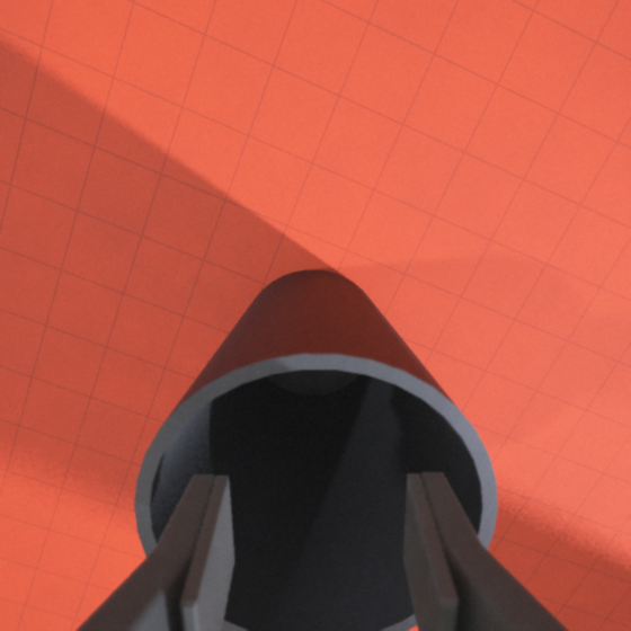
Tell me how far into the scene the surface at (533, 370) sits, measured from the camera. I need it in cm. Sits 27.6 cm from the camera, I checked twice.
27.6 cm
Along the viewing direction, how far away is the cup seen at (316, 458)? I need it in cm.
23.1 cm
